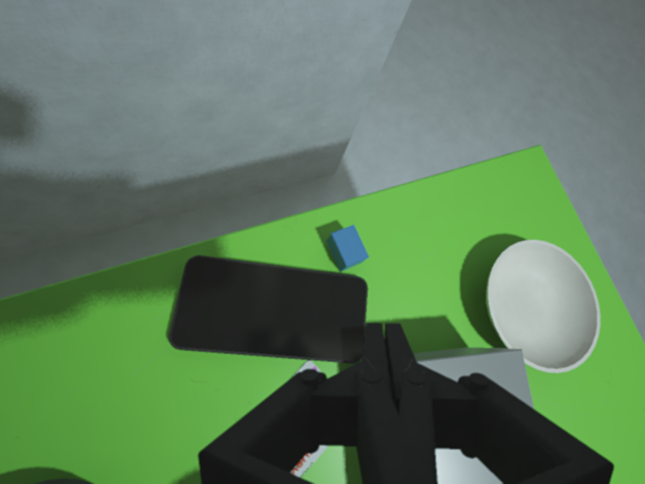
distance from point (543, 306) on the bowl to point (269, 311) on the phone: 25.2 cm
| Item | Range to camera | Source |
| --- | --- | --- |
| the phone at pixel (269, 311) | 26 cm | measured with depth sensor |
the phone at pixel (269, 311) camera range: 26 cm
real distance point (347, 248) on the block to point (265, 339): 9 cm
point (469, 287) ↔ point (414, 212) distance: 8.4 cm
